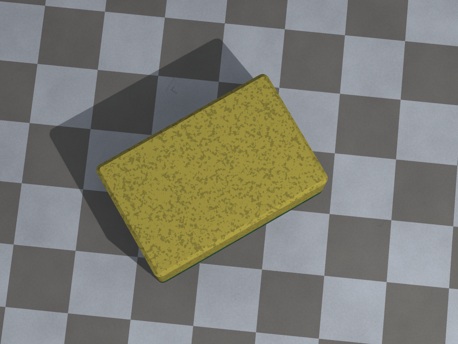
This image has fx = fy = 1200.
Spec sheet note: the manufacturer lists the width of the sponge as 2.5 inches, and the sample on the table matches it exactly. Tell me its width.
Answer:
2.5 inches.
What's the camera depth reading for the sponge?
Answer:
21.9 inches.
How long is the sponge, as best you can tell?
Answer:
3.6 inches.
